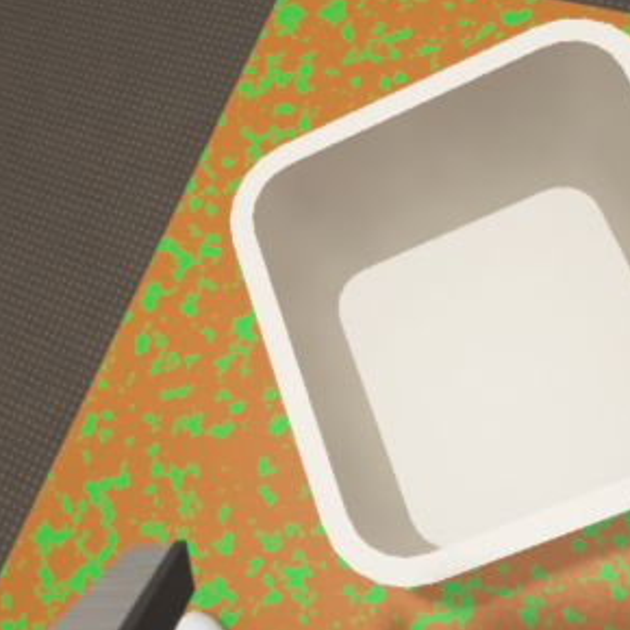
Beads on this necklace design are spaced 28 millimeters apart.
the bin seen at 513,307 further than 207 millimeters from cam yep
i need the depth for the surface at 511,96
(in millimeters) approx. 206 millimeters
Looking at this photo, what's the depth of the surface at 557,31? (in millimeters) approx. 190 millimeters
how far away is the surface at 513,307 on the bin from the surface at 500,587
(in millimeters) approx. 108 millimeters
